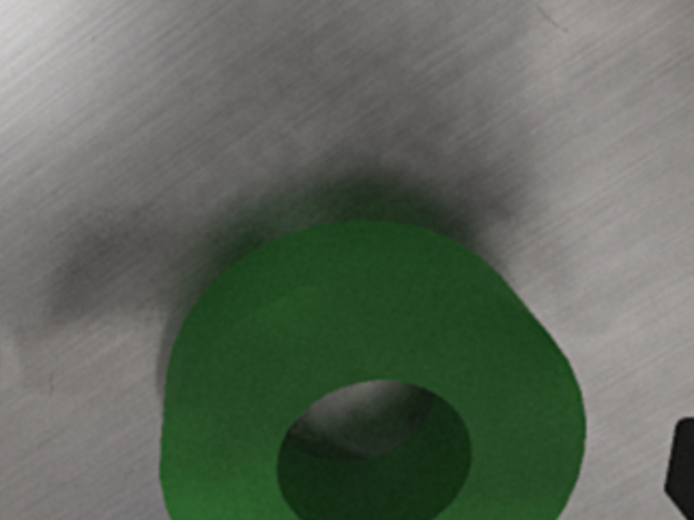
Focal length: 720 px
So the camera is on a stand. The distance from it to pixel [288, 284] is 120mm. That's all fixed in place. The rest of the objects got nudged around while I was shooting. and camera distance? 120mm.
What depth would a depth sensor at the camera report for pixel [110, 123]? 120mm.
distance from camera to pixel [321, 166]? 131mm.
